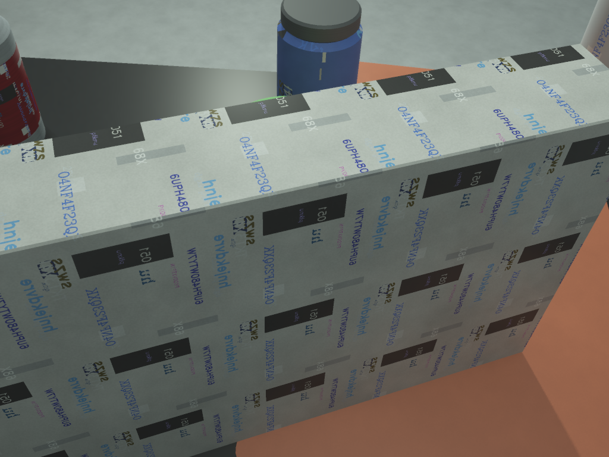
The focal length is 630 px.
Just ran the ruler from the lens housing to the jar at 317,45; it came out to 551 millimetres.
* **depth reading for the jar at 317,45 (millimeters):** 551
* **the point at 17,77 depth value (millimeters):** 543
